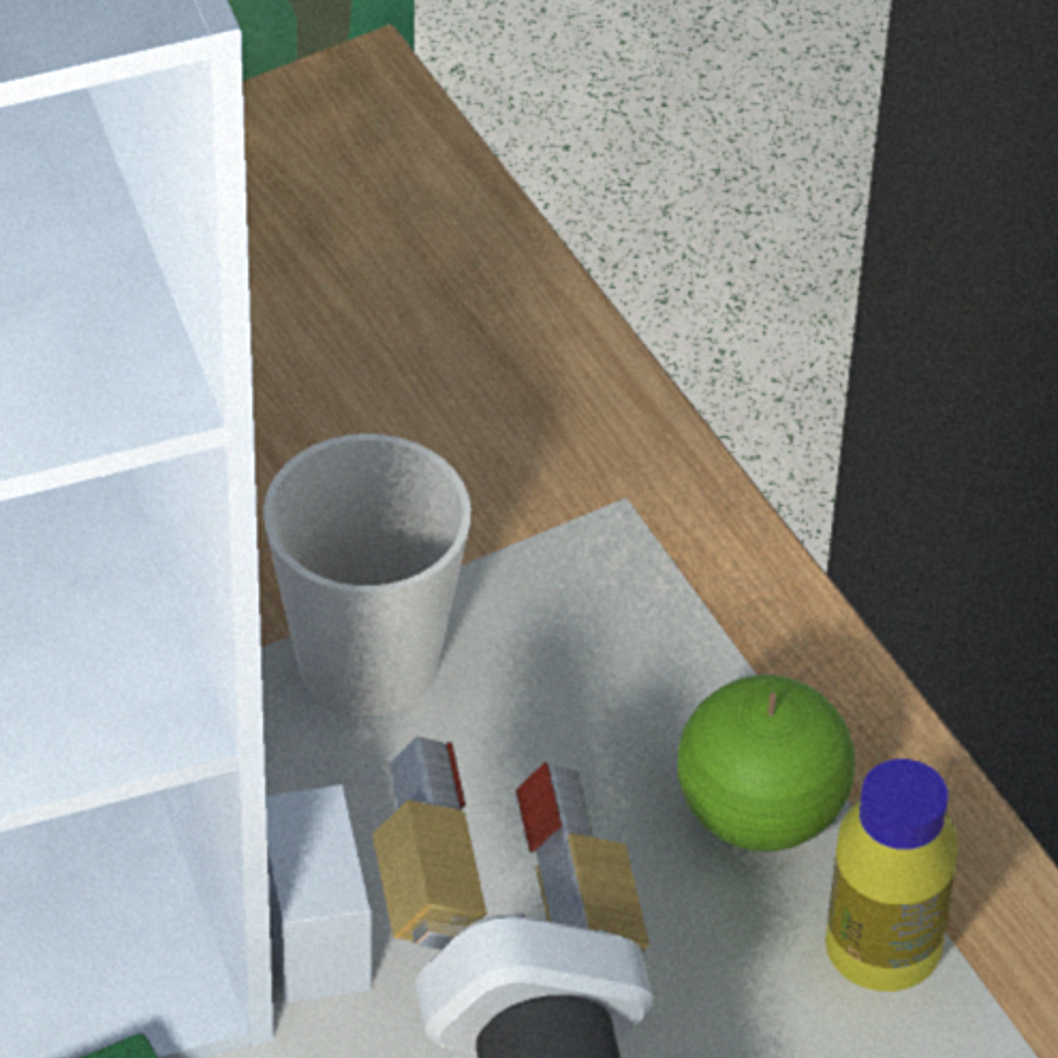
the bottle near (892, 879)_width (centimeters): 4
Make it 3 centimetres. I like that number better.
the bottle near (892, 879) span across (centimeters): 4
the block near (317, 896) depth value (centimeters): 169
